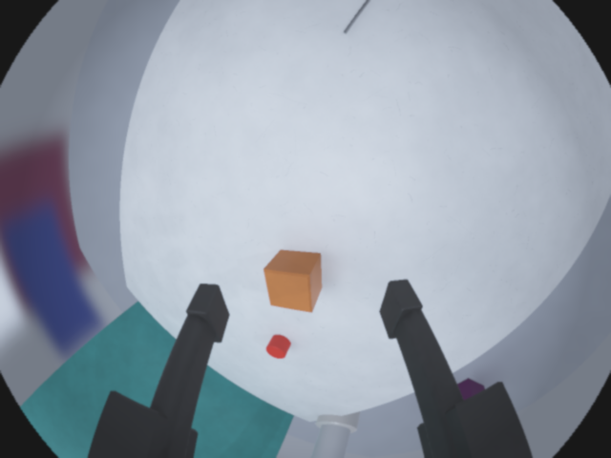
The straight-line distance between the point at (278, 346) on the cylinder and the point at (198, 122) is 0.25 m.
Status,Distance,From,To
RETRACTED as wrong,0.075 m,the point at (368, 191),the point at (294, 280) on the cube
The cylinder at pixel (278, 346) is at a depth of 0.211 m.
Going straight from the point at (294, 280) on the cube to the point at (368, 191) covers 0.082 m.
